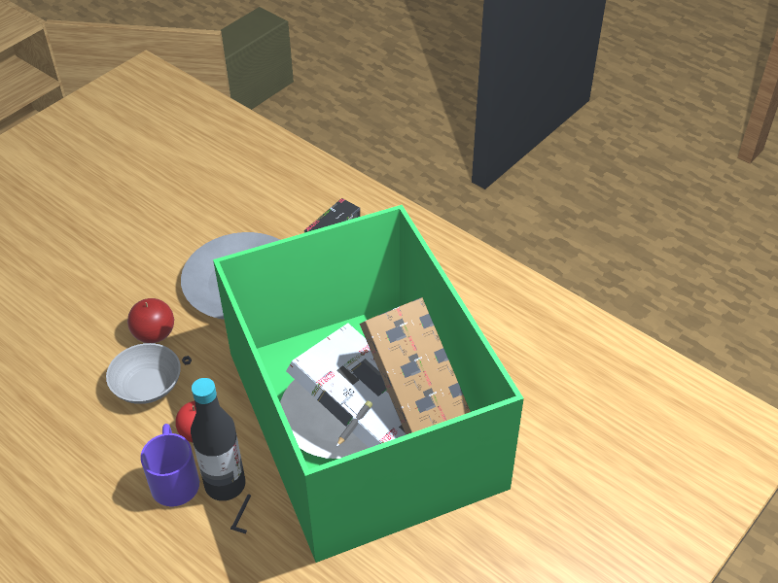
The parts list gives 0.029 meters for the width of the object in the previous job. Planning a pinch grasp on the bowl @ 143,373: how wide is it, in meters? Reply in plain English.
0.11 meters wide.

